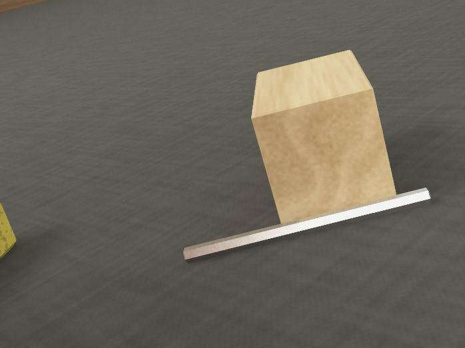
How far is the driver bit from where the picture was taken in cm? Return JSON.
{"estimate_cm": 21.5}
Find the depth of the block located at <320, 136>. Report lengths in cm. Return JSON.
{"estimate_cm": 21.3}
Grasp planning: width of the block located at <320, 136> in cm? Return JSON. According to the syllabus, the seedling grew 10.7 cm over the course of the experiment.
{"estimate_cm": 3.9}
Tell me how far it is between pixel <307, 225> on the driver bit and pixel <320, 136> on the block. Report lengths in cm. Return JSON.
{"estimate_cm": 2.9}
